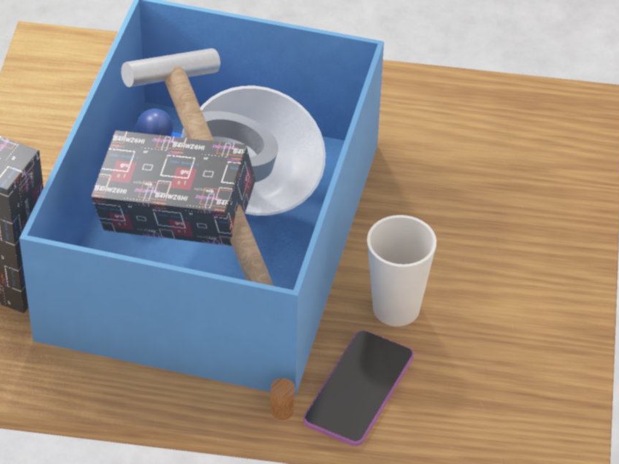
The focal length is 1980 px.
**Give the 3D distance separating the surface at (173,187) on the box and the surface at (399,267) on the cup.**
0.26 metres

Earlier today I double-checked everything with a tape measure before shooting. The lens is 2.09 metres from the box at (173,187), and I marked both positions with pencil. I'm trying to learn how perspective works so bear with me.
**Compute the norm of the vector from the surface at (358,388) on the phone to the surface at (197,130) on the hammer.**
0.33 metres

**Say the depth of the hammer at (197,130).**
2.13 metres

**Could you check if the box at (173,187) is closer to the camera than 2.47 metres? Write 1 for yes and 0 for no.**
1

